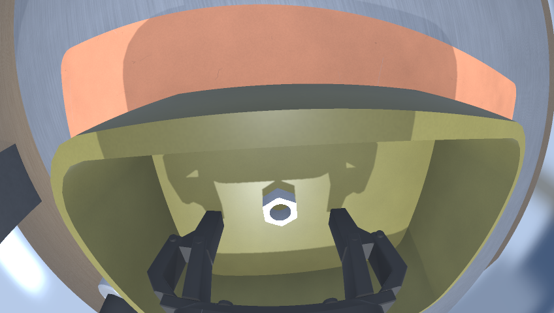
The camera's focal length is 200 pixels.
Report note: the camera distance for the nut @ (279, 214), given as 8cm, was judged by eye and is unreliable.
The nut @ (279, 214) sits 12.4cm from the camera.
